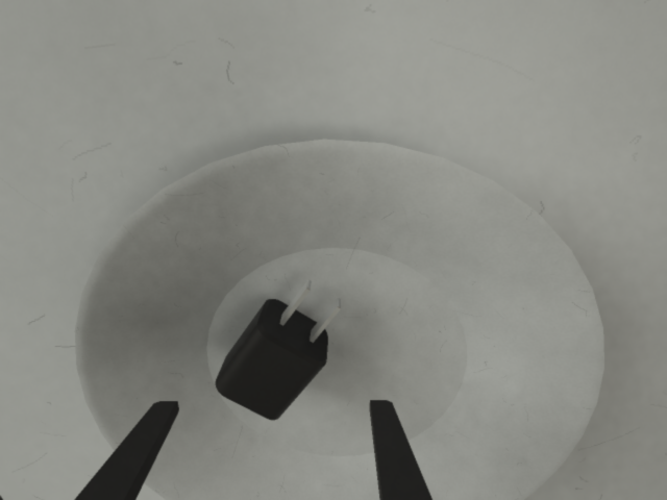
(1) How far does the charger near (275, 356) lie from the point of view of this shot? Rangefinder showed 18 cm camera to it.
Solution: 18 cm
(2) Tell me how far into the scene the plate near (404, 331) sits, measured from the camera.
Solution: Roughly 21.2 cm
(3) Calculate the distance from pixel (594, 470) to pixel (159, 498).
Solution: Roughly 30.4 cm
